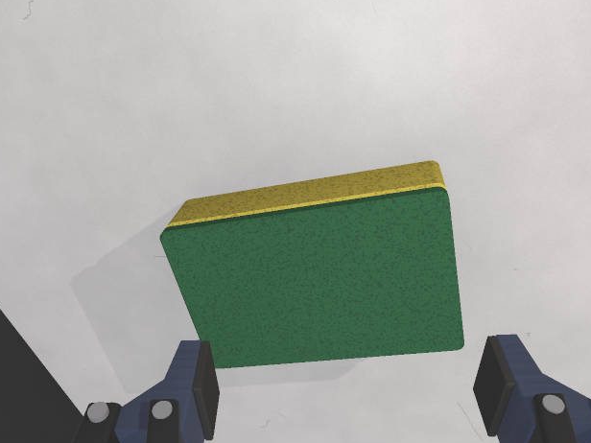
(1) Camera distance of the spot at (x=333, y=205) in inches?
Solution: Roughly 7.2 inches from the viewpoint.
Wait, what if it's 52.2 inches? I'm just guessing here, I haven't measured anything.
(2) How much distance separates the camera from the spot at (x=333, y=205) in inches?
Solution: I'd say 7.2 inches.
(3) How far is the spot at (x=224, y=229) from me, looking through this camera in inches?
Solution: Roughly 7.5 inches from the viewpoint.
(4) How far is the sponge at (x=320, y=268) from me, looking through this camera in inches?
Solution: Around 7.6 inches.
